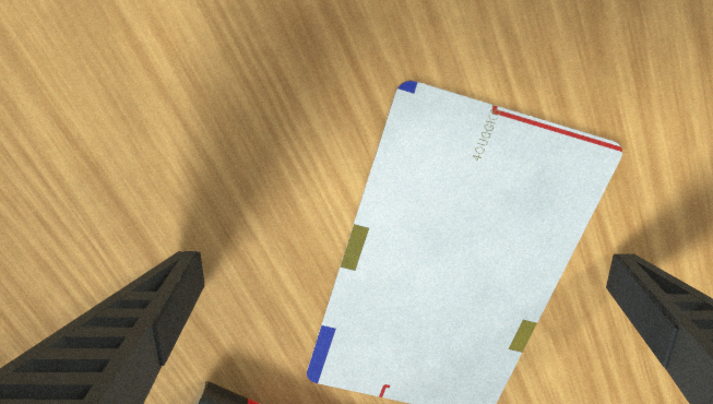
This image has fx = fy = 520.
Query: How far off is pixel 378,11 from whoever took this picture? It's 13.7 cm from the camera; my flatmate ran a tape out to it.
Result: The stated value is 13.7 cm.
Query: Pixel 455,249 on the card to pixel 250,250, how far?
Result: Straight line: 6.5 cm.
